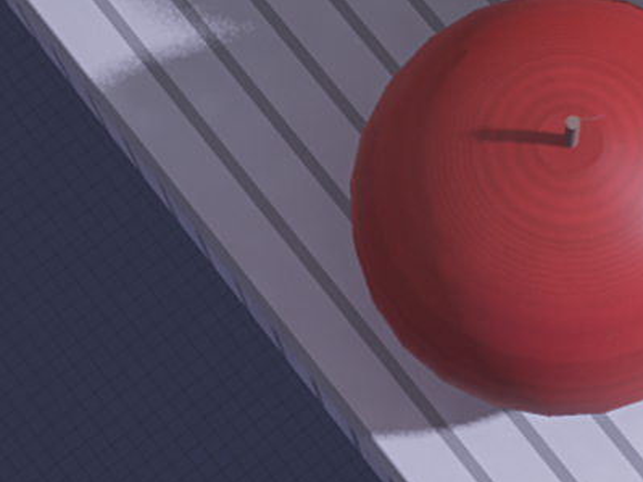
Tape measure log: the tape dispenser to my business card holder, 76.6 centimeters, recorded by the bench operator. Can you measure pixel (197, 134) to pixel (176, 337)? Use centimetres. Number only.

82.6

